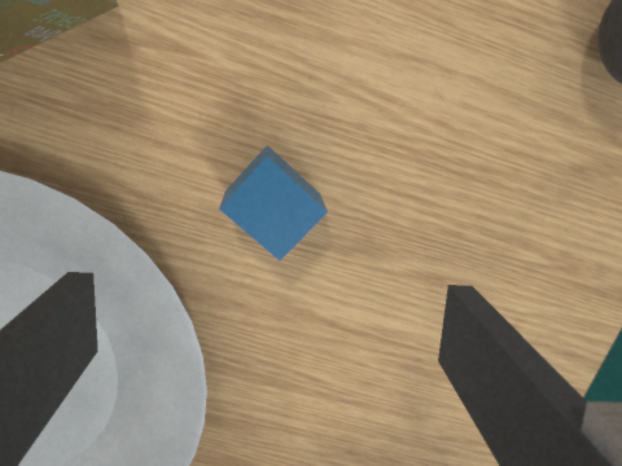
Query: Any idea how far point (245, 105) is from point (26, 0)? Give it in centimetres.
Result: 10.5cm
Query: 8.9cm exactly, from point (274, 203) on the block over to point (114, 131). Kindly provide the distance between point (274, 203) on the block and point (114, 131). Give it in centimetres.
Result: 8.9cm
